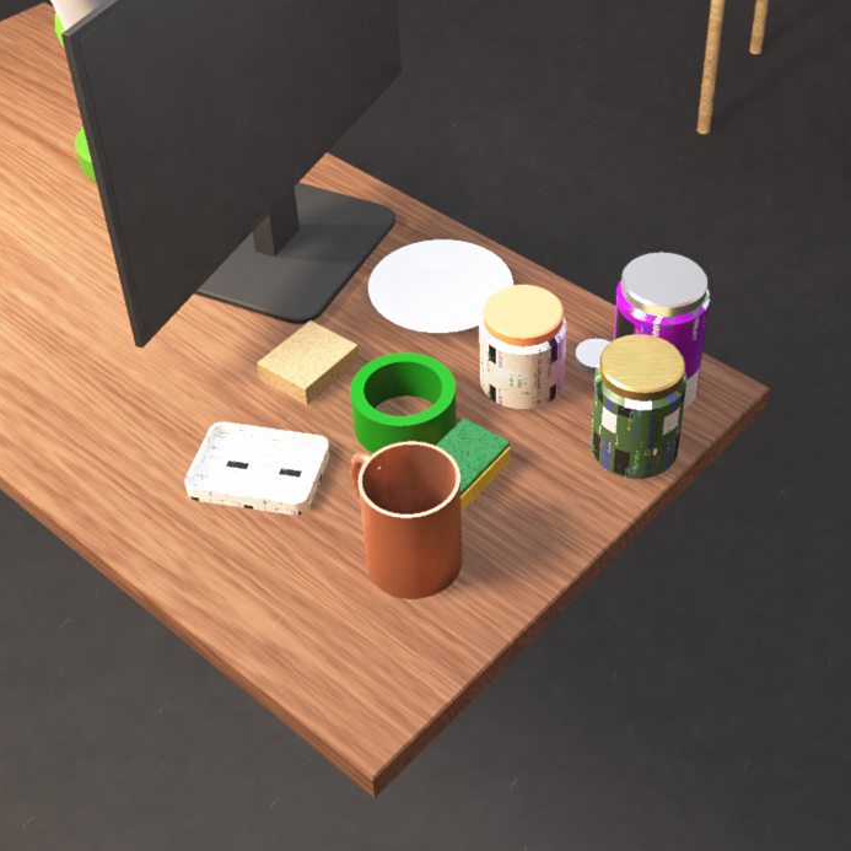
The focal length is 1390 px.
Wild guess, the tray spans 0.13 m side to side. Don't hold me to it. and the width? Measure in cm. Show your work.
Depth ≈ 132.0 cm
Opposite edges: (196, 459), (320, 477)
Span in pixels = √((320 − 196)² + (477 − 459)²) = 125 px
Actual span = depth × span in pixels / focal length = 132.0 × 125 / 1390 = 11.9 cm
